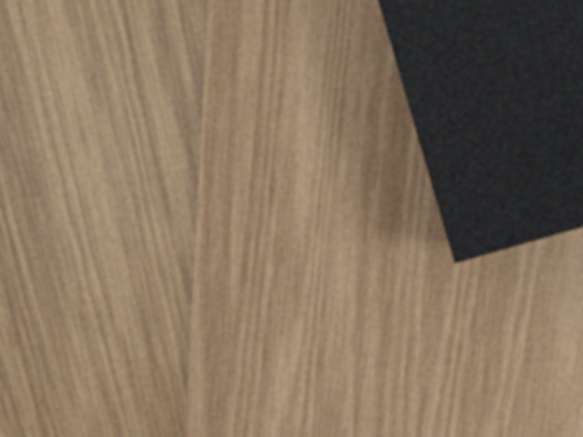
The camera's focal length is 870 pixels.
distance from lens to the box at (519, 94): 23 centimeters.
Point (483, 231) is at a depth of 23.8 centimeters.
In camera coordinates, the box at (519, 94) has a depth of 23 centimeters.
